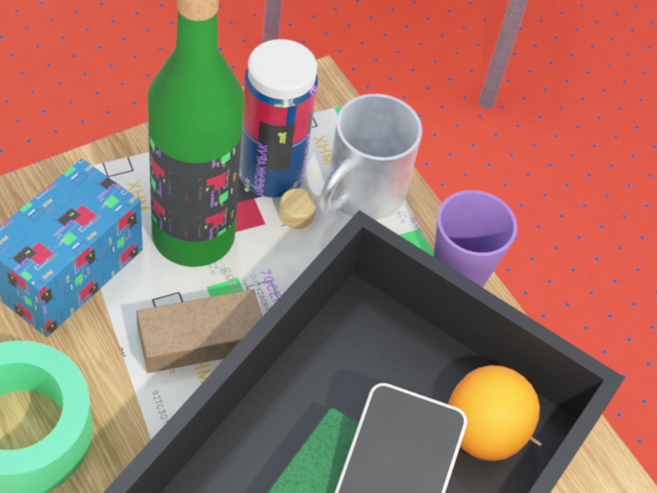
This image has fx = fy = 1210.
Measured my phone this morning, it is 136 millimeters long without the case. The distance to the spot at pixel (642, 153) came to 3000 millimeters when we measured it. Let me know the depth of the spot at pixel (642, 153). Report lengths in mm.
3000
